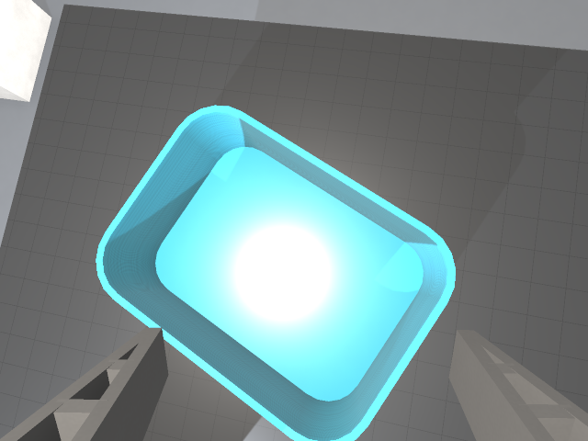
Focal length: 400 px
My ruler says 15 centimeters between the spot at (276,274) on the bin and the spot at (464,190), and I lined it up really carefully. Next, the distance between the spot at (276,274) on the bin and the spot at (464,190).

15 centimeters

